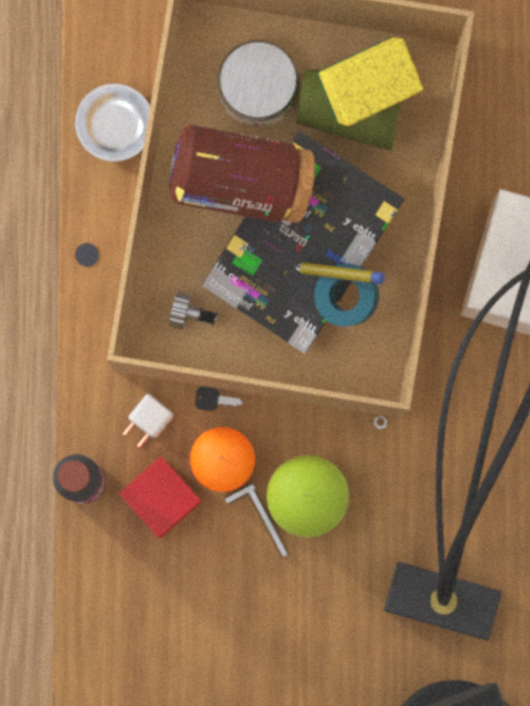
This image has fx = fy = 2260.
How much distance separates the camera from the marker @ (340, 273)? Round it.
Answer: 2.2 m
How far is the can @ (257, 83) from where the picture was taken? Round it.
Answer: 2.3 m
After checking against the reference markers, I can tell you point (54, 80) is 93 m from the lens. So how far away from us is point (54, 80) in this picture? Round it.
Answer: It looks closer to 3 m, so I'd double-check that 93 m.
